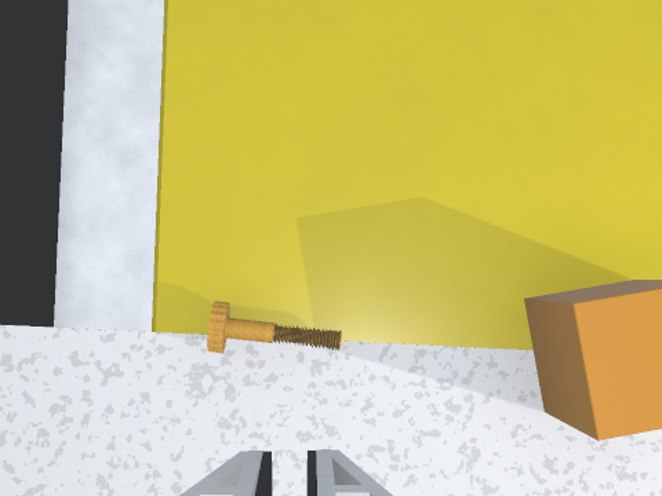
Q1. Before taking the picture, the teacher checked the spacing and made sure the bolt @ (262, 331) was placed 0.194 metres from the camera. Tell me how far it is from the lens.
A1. It's 0.194 metres away.

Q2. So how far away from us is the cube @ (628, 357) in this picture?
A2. Depth: 0.174 metres.

